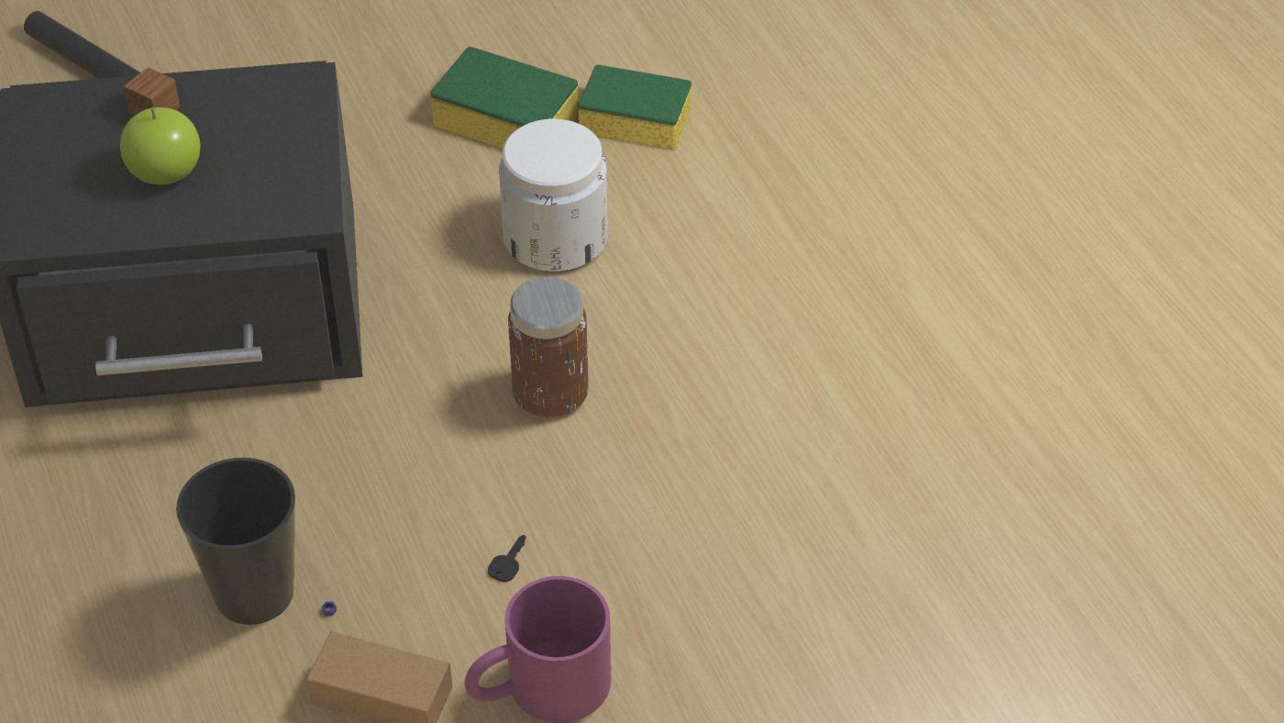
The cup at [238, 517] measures 0.08 metres across.
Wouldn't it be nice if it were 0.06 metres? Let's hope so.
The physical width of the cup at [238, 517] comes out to 0.08 metres.
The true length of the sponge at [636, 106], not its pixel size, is 0.1 metres.
